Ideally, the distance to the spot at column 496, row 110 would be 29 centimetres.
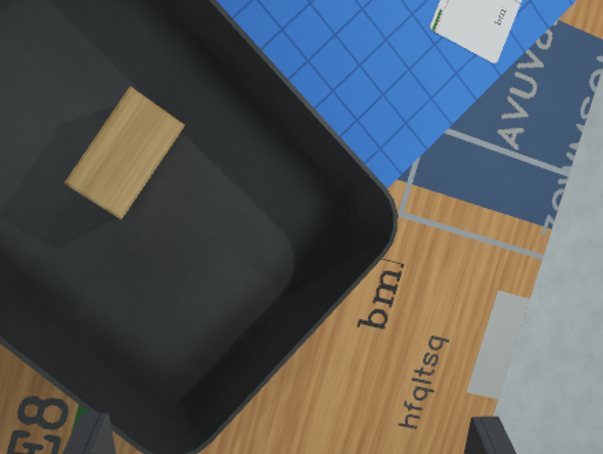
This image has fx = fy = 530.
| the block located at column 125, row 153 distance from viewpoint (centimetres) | 25.9 |
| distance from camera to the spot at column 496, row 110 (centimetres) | 37.2 |
